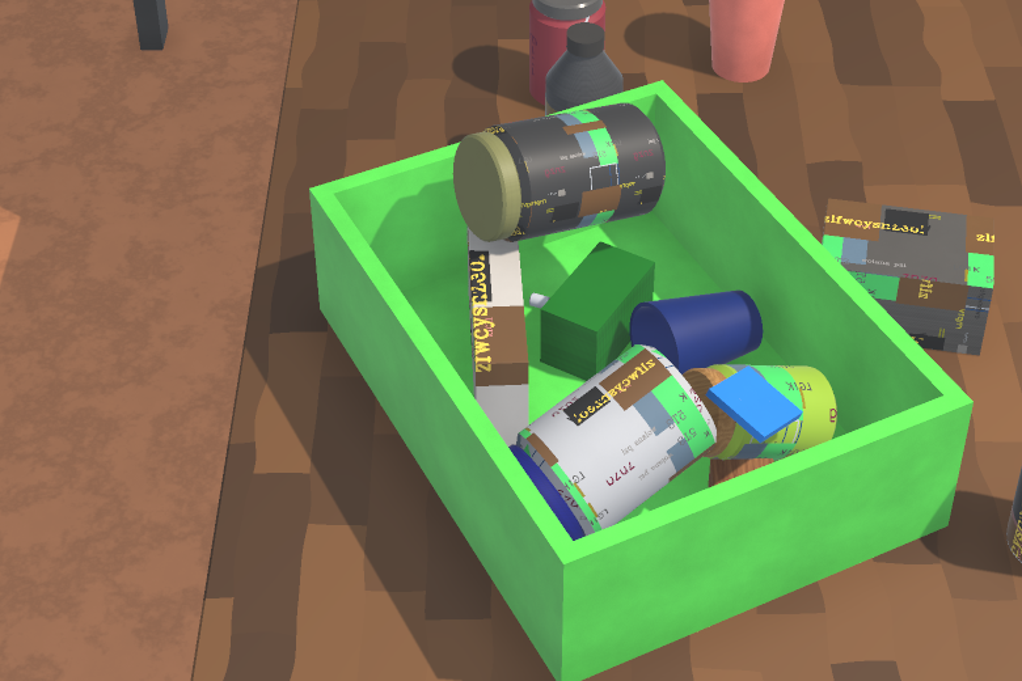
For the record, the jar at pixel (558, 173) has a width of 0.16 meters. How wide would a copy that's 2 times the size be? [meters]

0.32

